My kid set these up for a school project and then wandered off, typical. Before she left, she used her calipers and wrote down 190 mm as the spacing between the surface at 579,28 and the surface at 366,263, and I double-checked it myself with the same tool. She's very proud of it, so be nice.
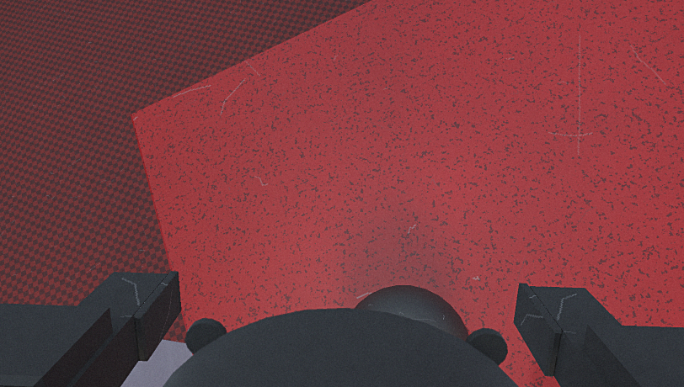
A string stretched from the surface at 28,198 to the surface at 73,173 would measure 124 mm.
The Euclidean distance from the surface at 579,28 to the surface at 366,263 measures 190 mm.
